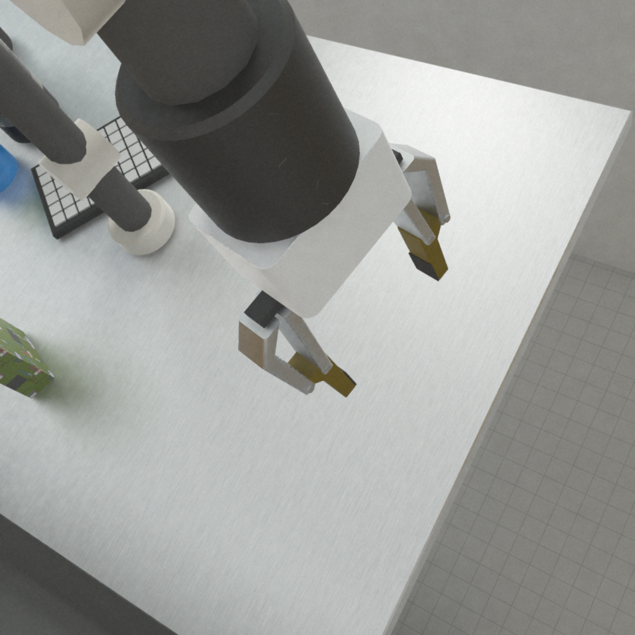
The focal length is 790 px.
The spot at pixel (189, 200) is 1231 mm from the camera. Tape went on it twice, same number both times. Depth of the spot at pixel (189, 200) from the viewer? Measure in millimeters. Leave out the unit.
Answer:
1231
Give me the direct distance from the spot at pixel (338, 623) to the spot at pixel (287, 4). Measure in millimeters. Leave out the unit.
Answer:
768
